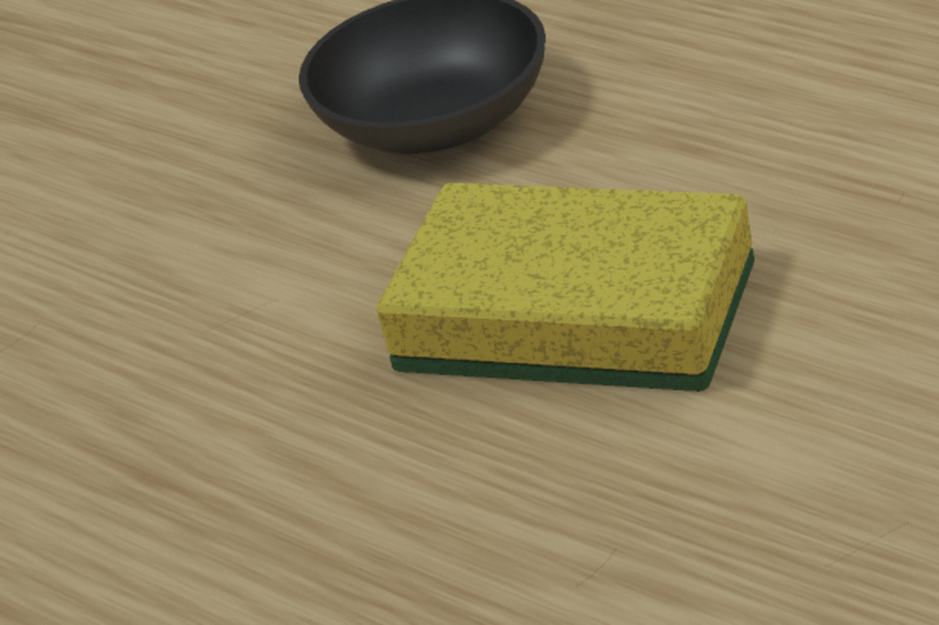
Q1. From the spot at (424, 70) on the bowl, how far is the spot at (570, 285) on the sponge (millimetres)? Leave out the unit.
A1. 184

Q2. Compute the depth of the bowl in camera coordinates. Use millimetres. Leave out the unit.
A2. 862

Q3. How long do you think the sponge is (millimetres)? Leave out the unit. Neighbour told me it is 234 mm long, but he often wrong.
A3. 110

